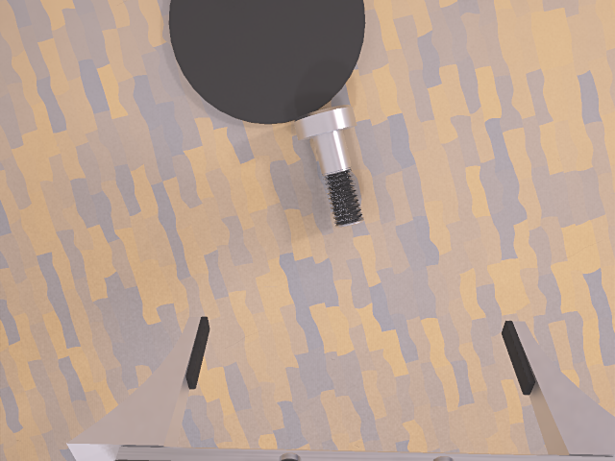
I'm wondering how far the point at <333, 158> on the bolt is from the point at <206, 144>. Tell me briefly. I'd say 72 millimeters.
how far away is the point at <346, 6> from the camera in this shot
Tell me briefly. 256 millimeters or so.
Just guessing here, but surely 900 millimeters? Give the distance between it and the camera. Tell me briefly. It's 256 millimeters away.
